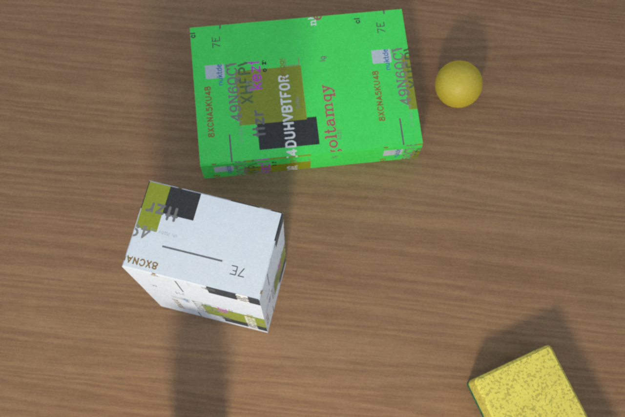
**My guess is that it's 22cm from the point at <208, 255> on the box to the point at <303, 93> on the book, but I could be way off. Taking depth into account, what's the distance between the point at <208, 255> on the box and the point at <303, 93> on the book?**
about 23cm

